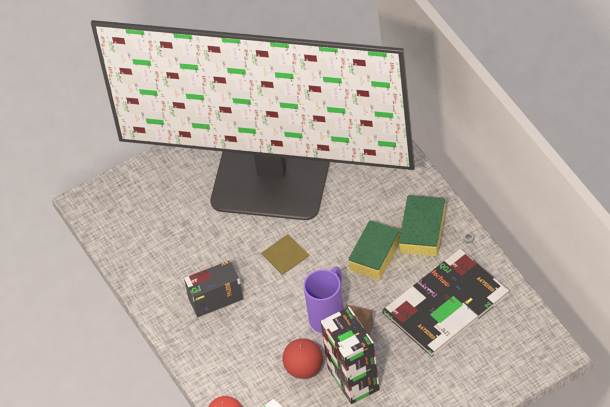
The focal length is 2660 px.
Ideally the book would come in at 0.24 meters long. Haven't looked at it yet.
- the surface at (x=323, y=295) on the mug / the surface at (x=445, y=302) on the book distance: 0.24 meters.
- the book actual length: 0.21 meters.
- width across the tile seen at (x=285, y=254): 0.07 meters.
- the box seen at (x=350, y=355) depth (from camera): 4.87 meters.
